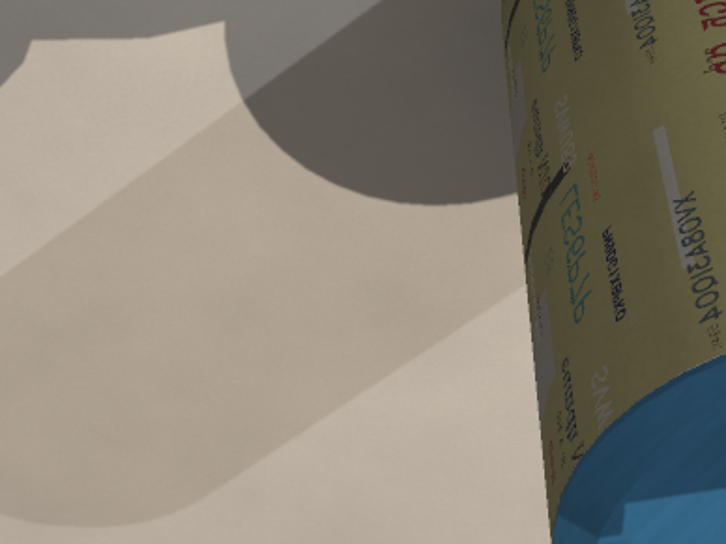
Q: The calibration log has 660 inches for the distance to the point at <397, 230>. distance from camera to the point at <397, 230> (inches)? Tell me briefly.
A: Roughly 11.7 inches. The 660 inches figure must have the wrong number or unit.
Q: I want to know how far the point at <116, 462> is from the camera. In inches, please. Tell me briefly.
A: Roughly 13.6 inches.
